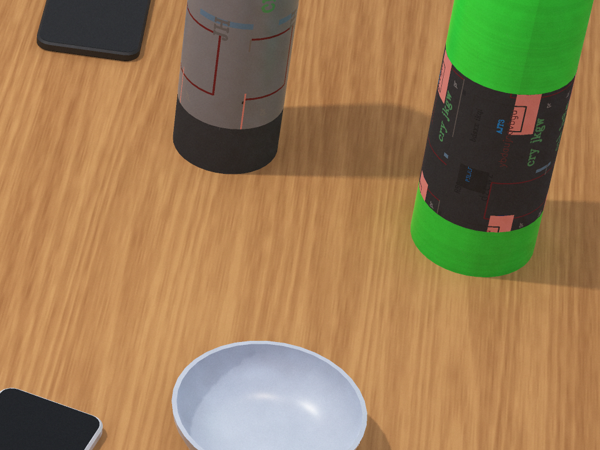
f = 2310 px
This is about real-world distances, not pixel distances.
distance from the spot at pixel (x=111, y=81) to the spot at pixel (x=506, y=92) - 0.35 metres.
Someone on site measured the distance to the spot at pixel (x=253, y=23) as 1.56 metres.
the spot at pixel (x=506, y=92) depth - 1.49 metres.
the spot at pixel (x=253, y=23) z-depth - 1.56 metres.
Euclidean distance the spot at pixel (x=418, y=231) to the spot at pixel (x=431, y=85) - 0.2 metres.
